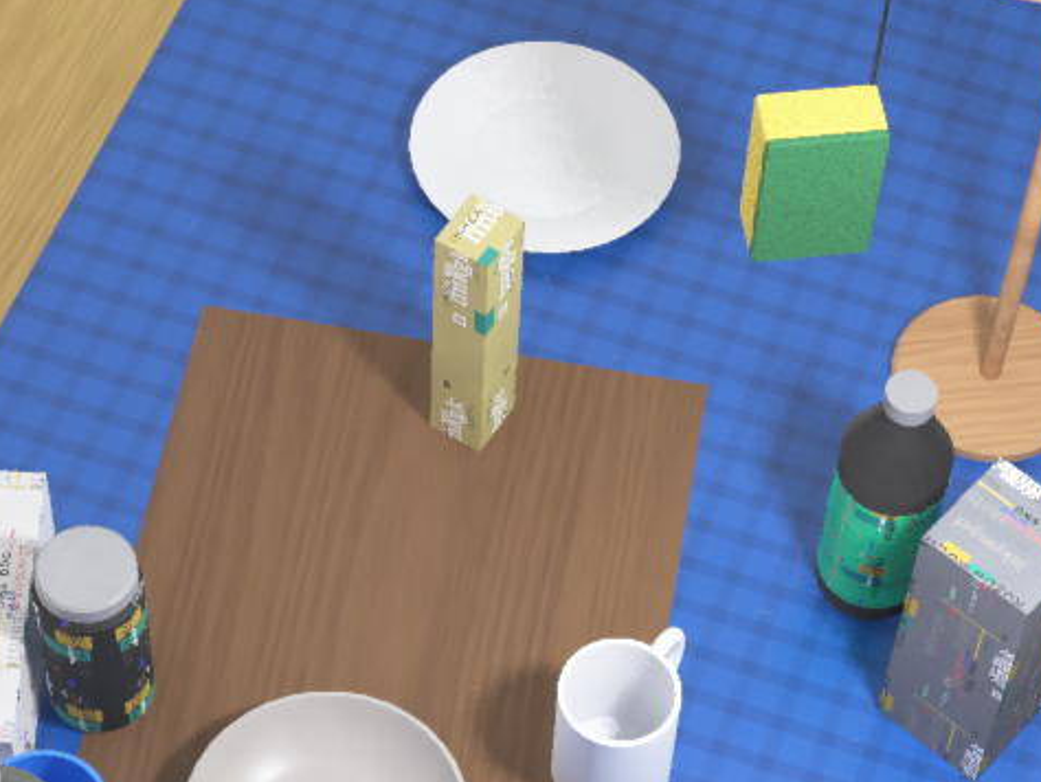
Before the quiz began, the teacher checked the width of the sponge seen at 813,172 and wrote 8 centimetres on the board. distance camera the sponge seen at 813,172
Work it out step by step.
Real size ≈ 8.0 cm, as given
Endpoints: (745, 173), (881, 173)
Apparent size = 881 − 745 = 136 px
Focal length ≈ 3230 px
Distance = focal length × real size / apparent size = 3230 × 8.0 / 136 = 190.0 cm
